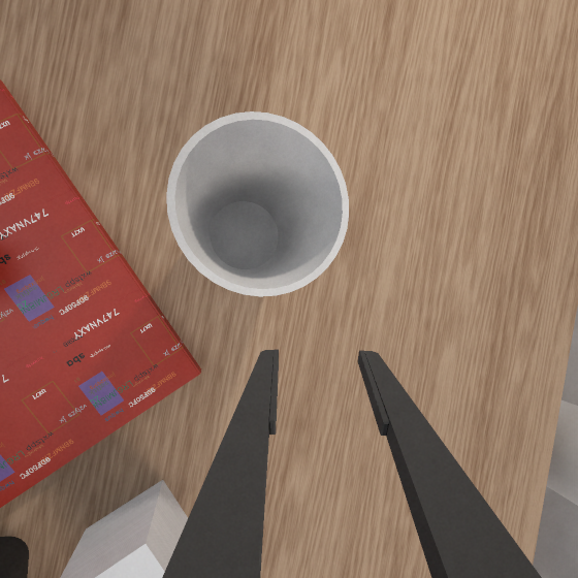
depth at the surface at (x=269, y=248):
21.4 centimeters.
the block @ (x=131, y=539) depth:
16.4 centimeters.
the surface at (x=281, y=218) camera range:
20.2 centimeters.
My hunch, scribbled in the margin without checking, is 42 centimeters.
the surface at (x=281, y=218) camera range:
20.2 centimeters.
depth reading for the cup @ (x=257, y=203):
21 centimeters.
